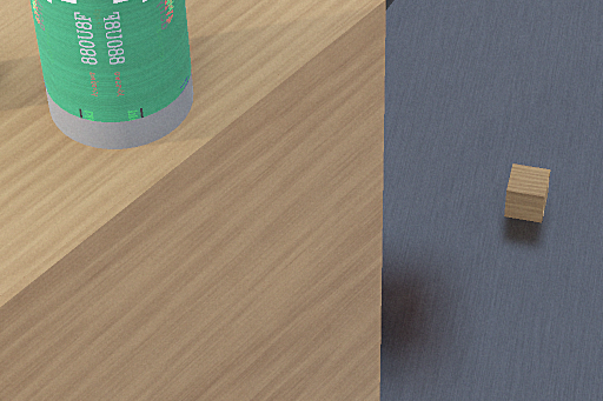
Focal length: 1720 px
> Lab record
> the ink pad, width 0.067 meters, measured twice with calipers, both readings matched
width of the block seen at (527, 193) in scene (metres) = 0.03
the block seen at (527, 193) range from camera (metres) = 1.34
